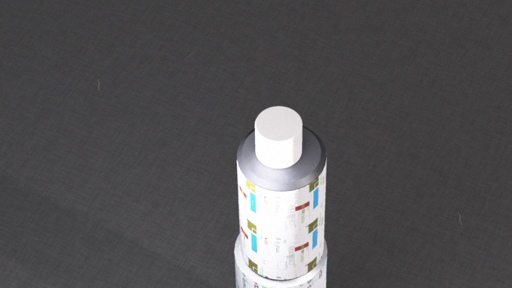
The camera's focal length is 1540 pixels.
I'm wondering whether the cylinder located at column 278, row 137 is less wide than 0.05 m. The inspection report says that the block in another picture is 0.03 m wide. yes
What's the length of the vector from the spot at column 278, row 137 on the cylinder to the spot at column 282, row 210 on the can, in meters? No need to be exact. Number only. 0.06
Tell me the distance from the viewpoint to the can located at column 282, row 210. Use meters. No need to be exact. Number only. 1.13
